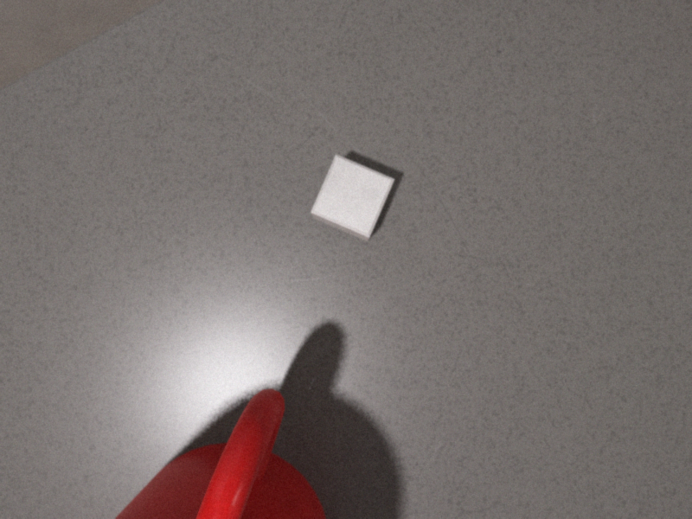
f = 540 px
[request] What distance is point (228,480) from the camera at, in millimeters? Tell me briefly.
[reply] In camera coordinates, point (228,480) has a depth of 123 millimeters.
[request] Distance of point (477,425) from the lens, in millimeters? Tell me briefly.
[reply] In camera coordinates, point (477,425) has a depth of 215 millimeters.
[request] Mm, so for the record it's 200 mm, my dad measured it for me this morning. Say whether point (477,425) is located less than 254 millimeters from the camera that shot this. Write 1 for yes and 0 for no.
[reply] 1
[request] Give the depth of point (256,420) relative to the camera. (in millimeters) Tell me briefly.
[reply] In camera coordinates, point (256,420) has a depth of 128 millimeters.
